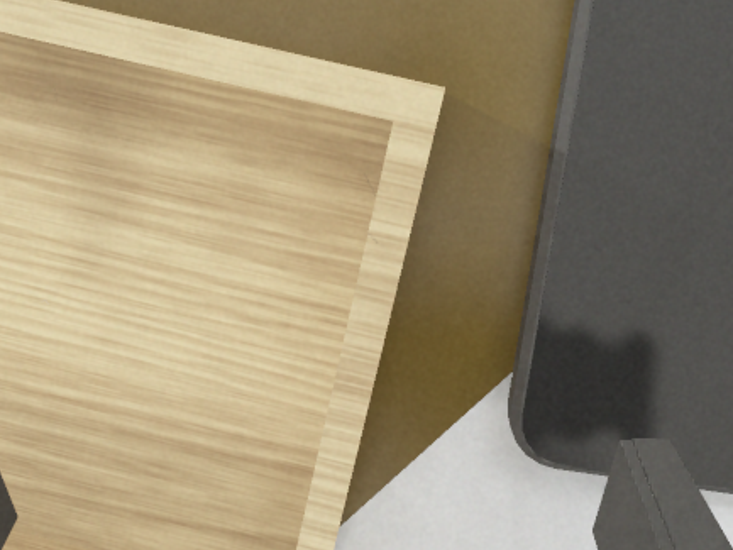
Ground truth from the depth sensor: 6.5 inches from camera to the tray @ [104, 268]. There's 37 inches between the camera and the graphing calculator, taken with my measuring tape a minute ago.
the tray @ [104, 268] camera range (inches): 6.5
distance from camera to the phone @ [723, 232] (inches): 5.7
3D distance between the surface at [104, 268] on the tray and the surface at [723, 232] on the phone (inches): 5.3
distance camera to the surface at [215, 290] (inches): 6.5
